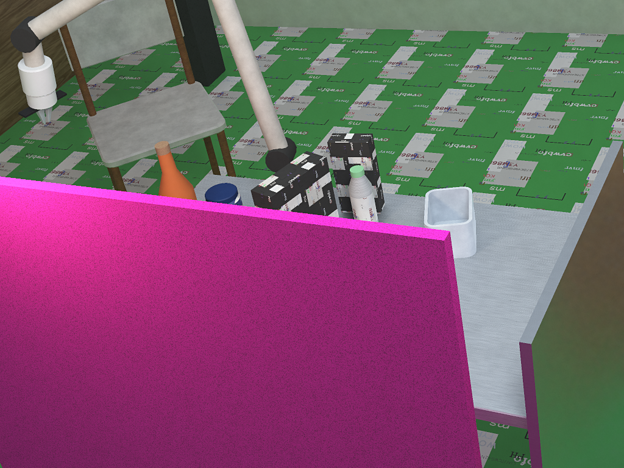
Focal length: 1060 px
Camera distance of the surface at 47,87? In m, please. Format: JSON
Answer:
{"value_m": 2.37}
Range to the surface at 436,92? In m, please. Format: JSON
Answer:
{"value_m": 4.5}
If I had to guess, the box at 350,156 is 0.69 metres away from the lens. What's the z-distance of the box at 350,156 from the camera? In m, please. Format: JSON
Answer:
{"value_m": 2.3}
